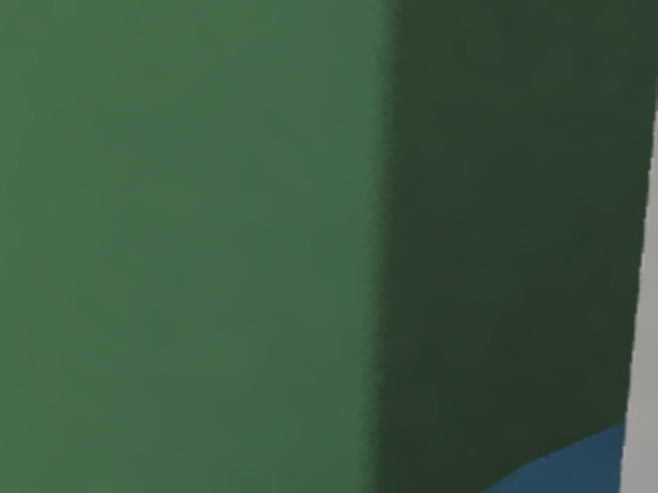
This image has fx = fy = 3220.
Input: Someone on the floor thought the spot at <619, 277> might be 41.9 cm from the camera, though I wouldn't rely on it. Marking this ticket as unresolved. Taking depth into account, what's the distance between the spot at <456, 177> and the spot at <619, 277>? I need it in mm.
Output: around 30 mm
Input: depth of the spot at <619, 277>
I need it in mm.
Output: around 369 mm
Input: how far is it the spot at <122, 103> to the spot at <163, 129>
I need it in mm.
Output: around 6 mm
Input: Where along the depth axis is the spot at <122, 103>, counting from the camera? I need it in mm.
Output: around 321 mm
